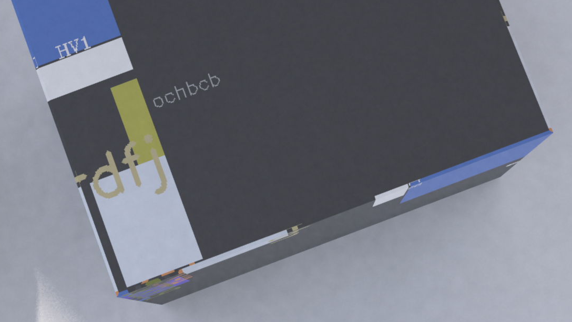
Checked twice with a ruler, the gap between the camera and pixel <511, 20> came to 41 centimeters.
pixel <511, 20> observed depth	41 centimeters.
